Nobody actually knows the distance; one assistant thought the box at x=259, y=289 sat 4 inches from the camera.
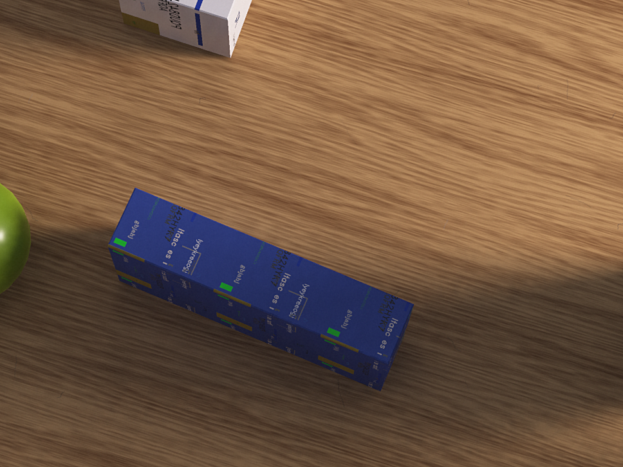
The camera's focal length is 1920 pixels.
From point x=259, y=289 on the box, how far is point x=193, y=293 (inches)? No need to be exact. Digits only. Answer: 2
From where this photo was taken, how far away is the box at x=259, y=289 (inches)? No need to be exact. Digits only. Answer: 44
